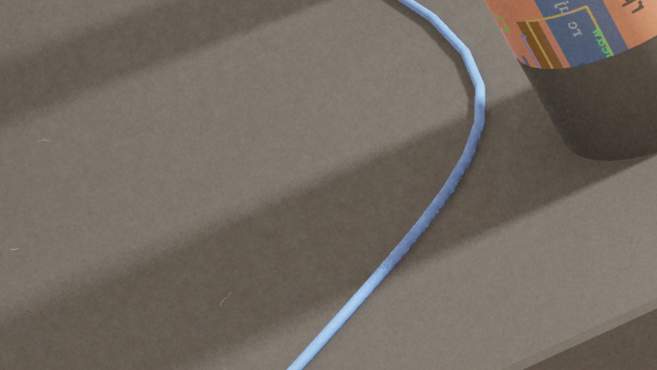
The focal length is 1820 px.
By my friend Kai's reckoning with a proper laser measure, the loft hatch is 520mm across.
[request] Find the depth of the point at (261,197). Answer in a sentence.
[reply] The camera is separated from the point at (261,197) by 755mm.
